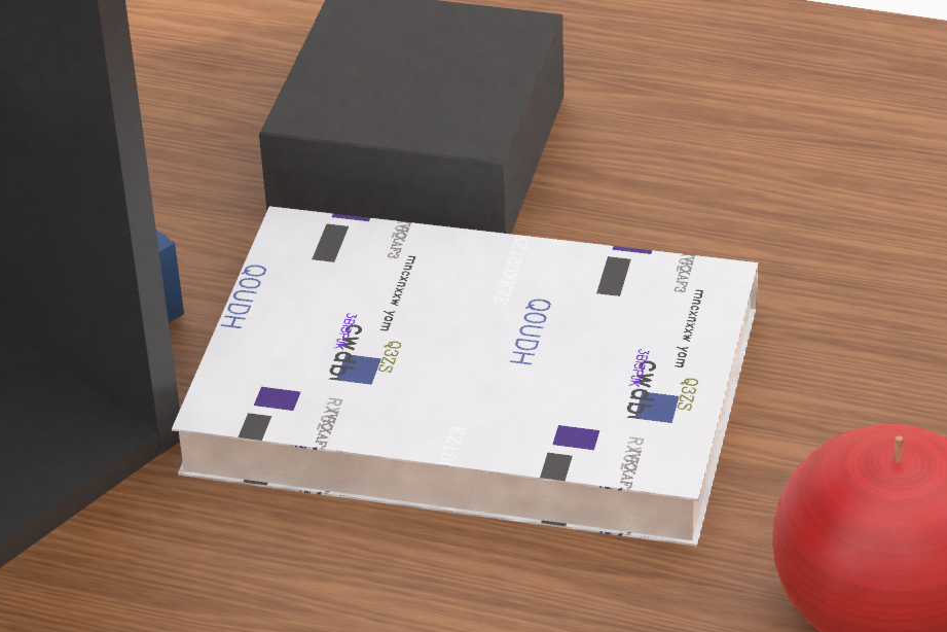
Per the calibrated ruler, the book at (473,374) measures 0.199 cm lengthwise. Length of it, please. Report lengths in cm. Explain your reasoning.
0.199 cm can't be right, so I'll go by the picture.
Depth ≈ 115.7 cm
Edges: (213, 334), (731, 405)
Size in pixels = √((731 - 213)² + (405 - 334)²) = 523 px
Focal length ≈ 3050 px
True size = depth · size in pixels / focal length = 115.7 · 523 / 3050 = 19.8 cm
